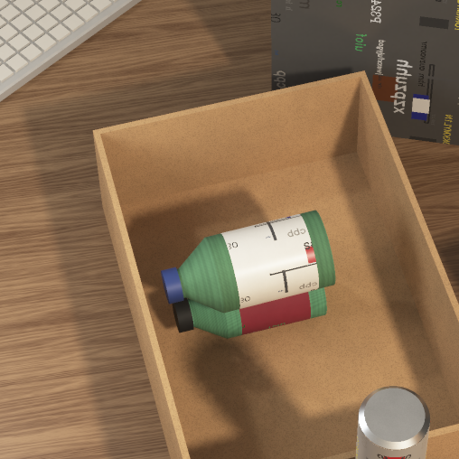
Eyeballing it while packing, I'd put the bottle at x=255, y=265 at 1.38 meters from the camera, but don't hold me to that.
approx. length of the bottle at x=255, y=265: 0.15 meters
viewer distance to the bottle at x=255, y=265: 1.6 meters
